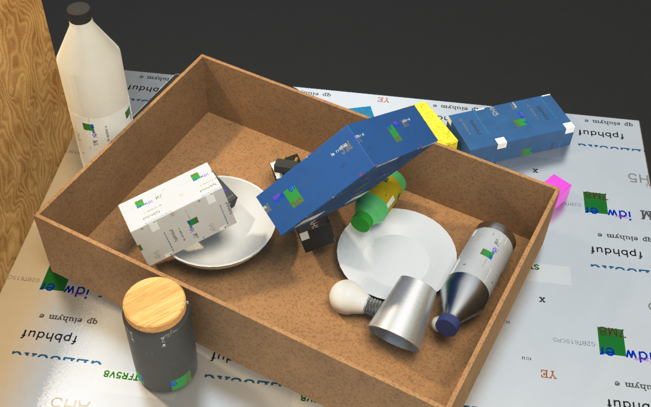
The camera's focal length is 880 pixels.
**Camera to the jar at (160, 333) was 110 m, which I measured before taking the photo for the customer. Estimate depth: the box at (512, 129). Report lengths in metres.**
Estimated at 1.423 m.

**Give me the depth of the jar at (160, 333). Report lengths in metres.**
110 m can't be right. It looks like about 1.036 m.

